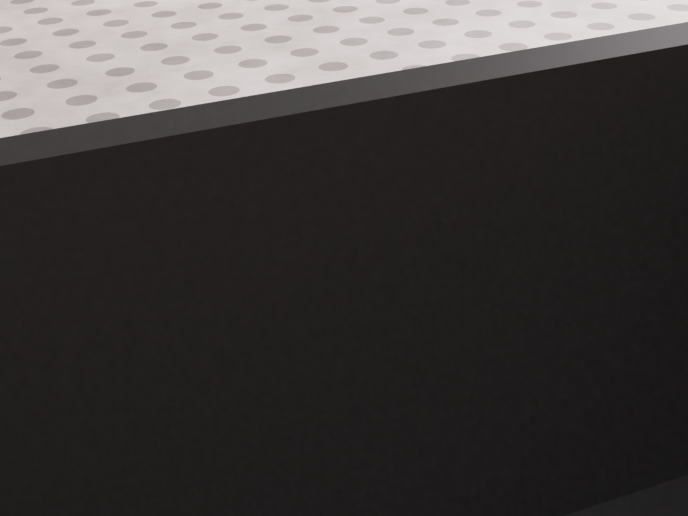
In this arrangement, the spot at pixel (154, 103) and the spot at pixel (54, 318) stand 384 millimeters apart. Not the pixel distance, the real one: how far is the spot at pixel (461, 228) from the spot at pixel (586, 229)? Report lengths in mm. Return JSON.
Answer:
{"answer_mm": 31}
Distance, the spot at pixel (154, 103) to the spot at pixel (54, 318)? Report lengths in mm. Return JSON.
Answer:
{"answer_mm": 384}
